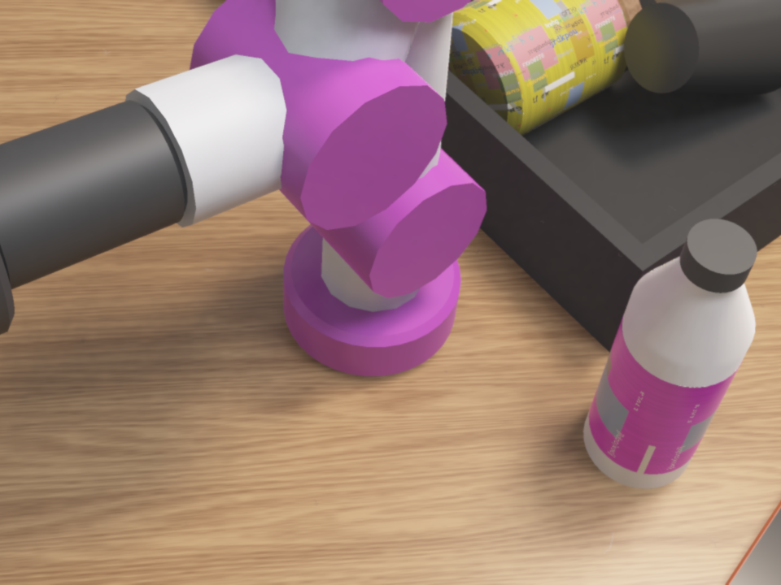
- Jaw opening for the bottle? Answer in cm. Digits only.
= 5.6
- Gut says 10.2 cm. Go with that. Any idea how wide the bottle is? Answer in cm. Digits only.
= 5.6
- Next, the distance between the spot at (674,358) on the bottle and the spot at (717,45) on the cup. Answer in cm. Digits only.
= 24.6
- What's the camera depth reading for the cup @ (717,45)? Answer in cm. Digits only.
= 72.4
